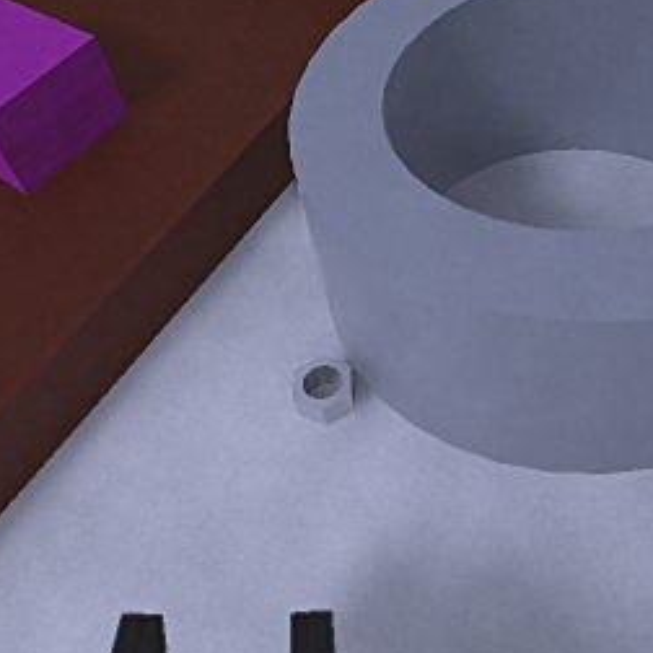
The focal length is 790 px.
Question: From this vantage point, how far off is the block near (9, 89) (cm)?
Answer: 22.3 cm

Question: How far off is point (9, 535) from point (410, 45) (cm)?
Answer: 13.6 cm

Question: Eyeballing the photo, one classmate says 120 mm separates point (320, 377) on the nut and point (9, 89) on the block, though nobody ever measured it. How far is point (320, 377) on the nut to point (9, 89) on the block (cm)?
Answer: 12.5 cm

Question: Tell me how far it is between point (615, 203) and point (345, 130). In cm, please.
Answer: 7.9 cm

